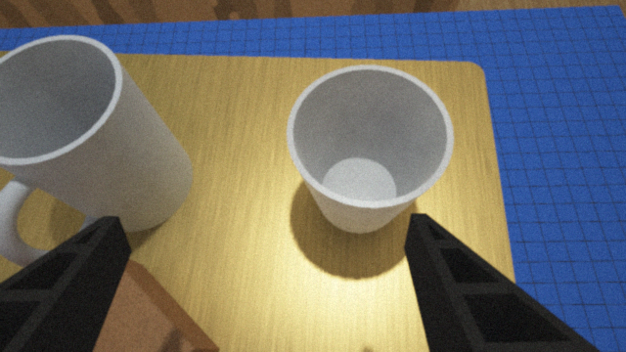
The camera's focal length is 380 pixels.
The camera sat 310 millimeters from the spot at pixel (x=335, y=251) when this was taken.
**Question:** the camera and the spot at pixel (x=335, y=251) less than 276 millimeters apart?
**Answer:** No

